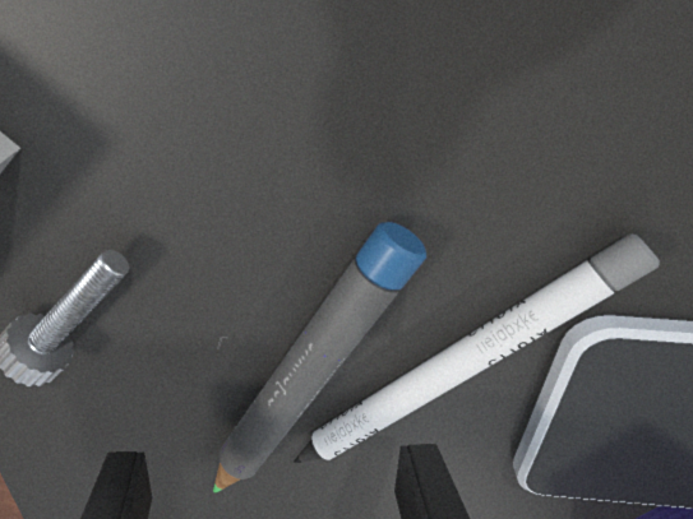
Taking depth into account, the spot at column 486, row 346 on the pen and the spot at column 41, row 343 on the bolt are 11.7 cm apart.
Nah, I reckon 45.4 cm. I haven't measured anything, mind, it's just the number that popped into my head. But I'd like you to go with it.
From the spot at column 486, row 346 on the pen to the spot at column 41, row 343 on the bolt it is 11.7 cm.
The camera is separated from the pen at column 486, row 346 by 14.7 cm.
